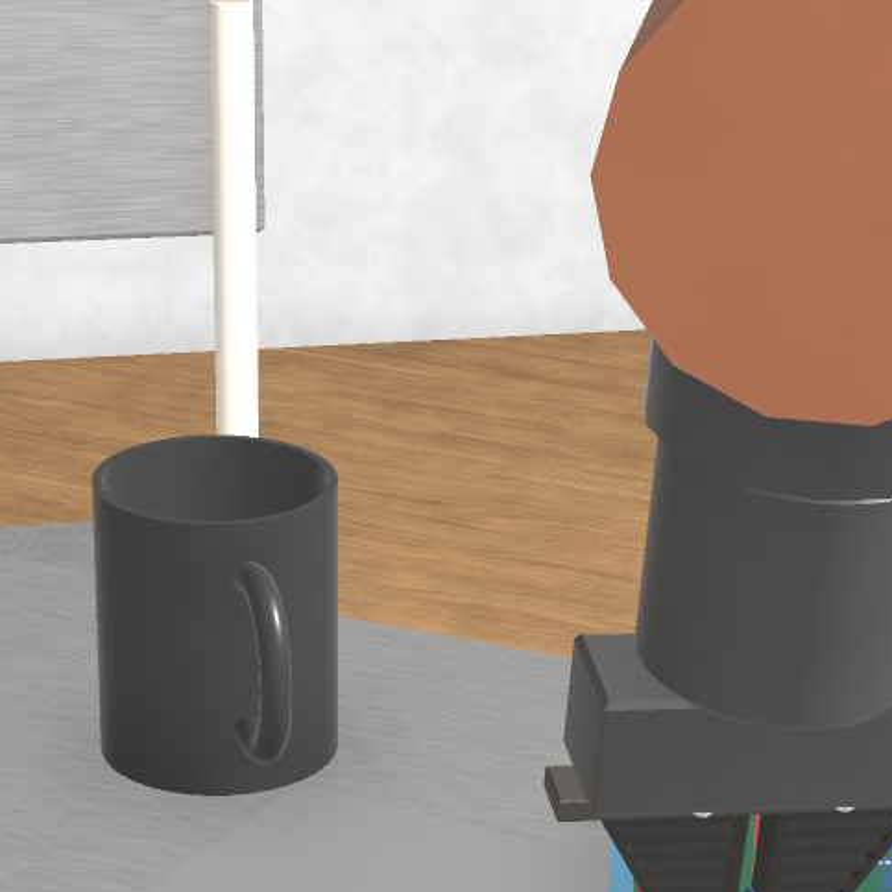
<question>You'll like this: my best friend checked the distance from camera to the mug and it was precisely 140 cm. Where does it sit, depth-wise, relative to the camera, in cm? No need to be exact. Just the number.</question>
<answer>140</answer>
